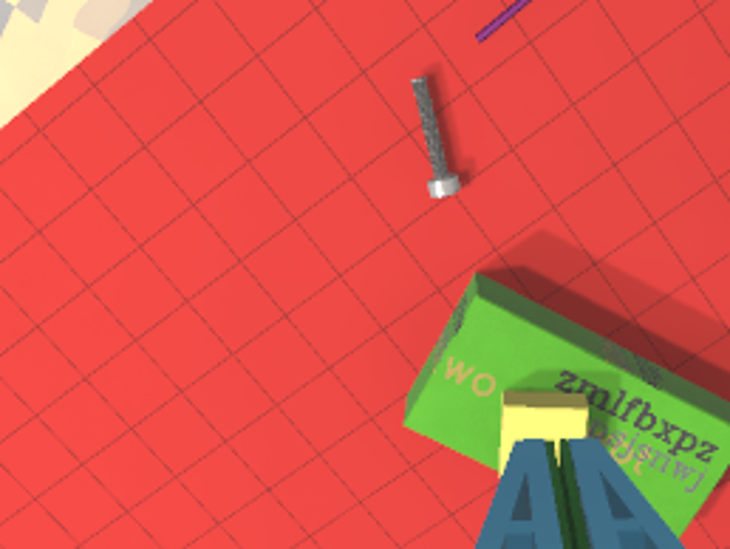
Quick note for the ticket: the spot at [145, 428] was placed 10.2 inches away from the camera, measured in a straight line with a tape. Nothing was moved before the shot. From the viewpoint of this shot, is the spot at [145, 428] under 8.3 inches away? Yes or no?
No.
